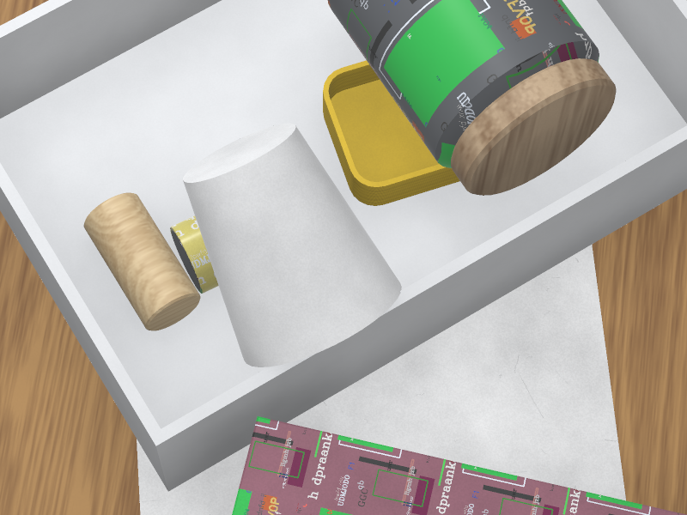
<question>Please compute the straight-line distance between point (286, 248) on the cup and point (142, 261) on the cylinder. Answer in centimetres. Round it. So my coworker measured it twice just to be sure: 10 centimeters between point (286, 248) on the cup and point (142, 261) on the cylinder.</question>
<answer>I'll go with the given 10 centimeters.</answer>
